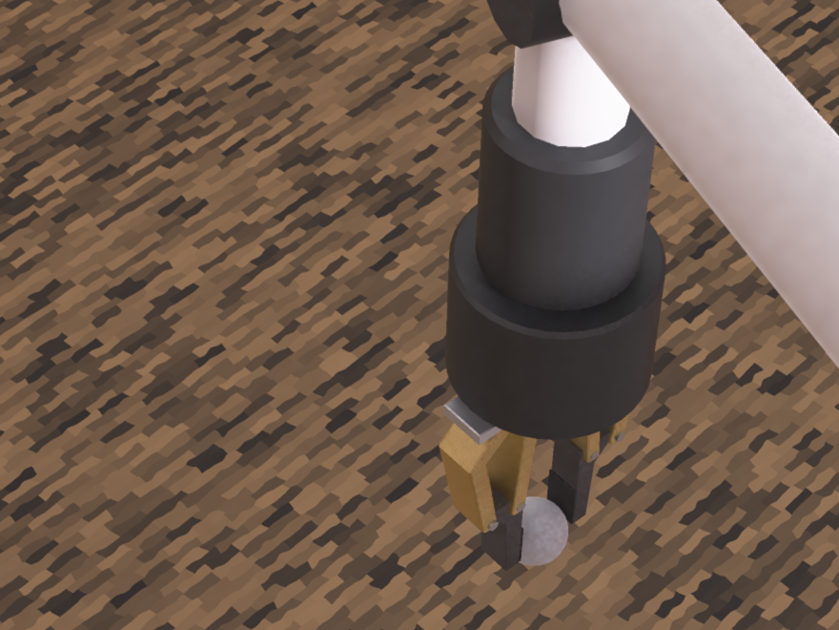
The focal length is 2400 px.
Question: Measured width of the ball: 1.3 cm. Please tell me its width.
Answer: 1.3 cm

